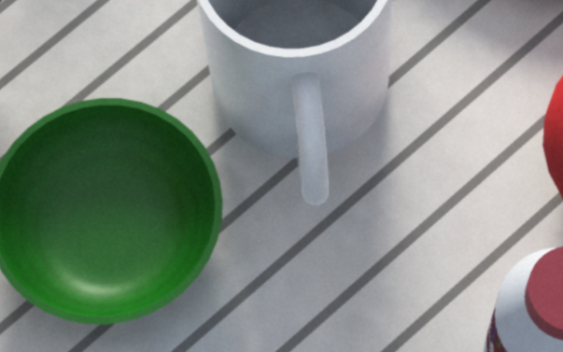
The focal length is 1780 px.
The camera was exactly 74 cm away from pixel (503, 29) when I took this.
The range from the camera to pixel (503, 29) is 74 cm.
